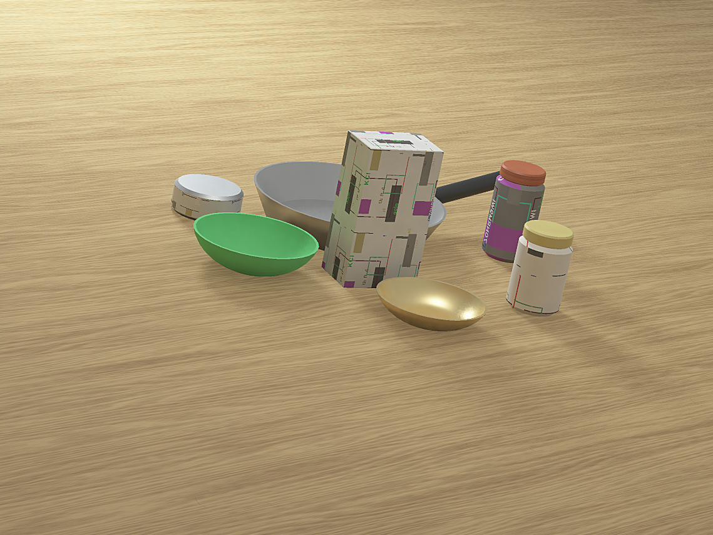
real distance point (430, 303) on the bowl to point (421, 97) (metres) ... 0.9
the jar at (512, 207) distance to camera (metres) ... 3.1
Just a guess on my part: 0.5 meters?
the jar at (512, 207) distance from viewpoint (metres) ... 3.1
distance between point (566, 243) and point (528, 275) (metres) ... 0.06
